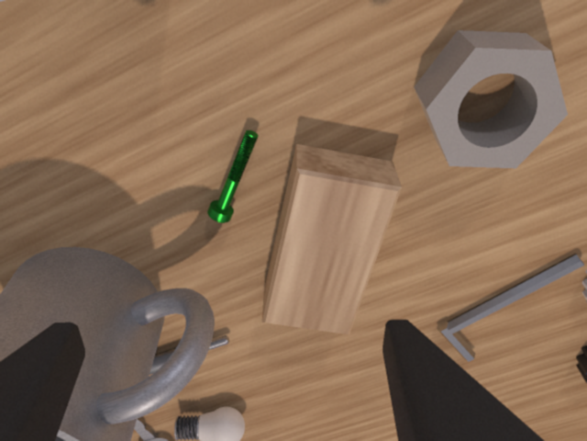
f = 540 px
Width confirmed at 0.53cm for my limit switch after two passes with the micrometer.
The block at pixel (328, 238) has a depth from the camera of 19cm.
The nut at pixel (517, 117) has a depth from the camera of 18cm.
